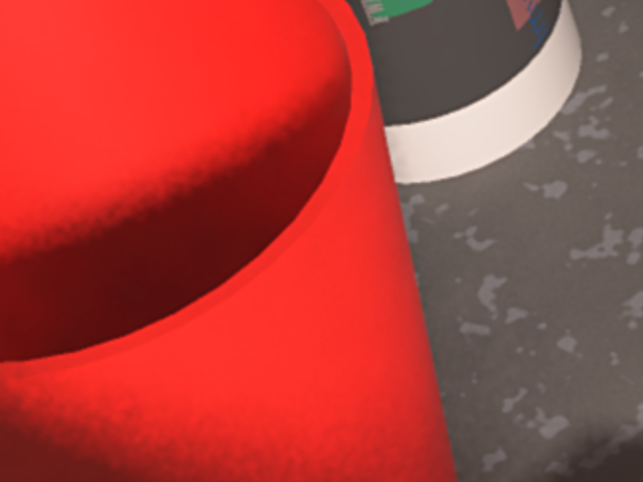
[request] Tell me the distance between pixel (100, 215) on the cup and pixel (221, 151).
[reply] 0.9 inches
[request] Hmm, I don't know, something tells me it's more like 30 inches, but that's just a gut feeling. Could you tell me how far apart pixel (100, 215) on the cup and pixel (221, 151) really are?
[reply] About 0.9 inches, straight-line.
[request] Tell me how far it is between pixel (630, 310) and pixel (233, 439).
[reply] It's about 4.8 inches.
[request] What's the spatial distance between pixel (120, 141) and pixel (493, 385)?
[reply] Roughly 3.3 inches.
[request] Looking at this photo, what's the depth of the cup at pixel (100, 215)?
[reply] I'd estimate 21.5 inches.
